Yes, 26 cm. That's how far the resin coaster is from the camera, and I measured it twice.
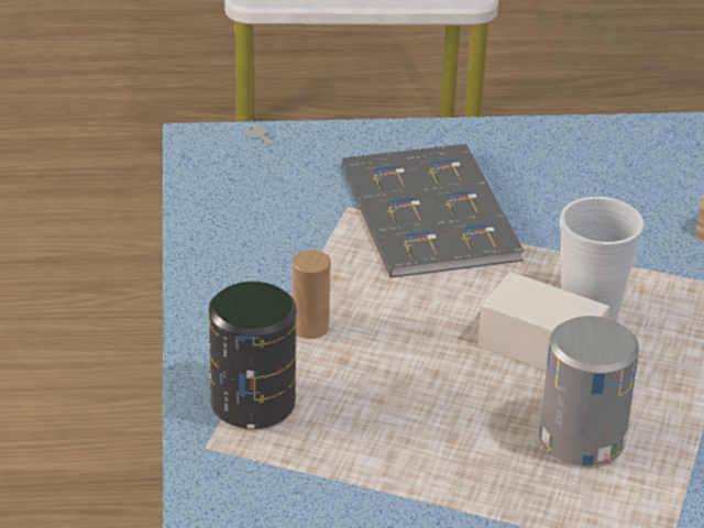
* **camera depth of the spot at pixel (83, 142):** 355 cm
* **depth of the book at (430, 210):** 189 cm
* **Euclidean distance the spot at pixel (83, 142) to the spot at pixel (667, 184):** 179 cm
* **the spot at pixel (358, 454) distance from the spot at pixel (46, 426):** 137 cm
